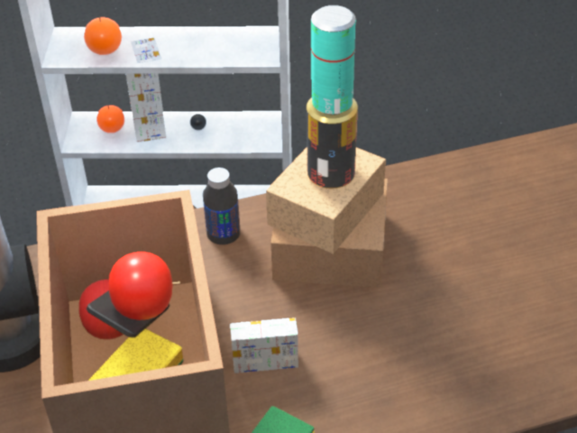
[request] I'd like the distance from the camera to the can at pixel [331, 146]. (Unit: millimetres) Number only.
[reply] 1334
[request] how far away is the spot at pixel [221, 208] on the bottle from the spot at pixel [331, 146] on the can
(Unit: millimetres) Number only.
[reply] 219
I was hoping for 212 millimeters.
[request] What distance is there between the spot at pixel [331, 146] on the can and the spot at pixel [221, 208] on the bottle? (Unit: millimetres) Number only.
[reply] 219
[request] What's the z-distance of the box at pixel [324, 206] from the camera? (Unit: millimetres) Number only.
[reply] 1368
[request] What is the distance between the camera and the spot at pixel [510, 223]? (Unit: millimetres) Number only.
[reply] 1543
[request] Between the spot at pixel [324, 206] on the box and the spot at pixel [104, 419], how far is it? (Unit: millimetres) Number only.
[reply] 407
